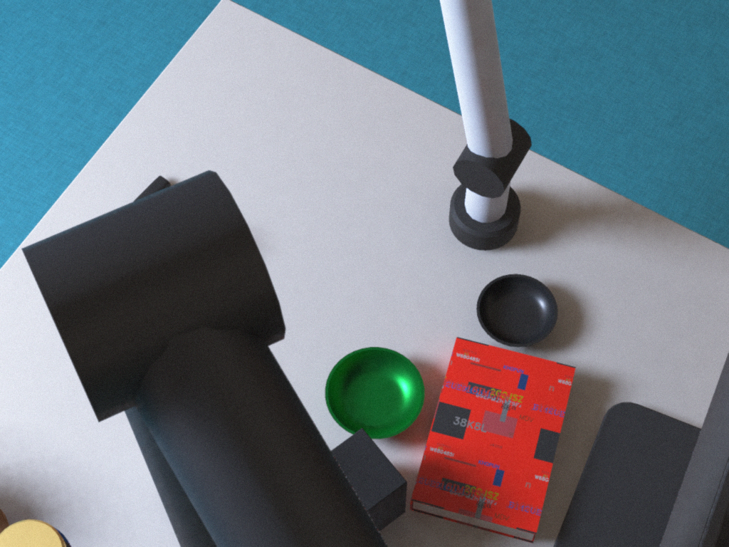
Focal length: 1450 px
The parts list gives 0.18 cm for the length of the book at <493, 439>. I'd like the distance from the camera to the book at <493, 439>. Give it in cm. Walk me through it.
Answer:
0.18 cm can't be right, so I'll go by the picture.
Real size ≈ 17.5 cm
Edge pixels: (471, 526), (515, 352)
Apparent size = √((515 − 471)² + (526 − 352)²) = 179 px
Depth = focal length × real size / apparent size = 1450 × 17.5 / 179 = 141.8 cm
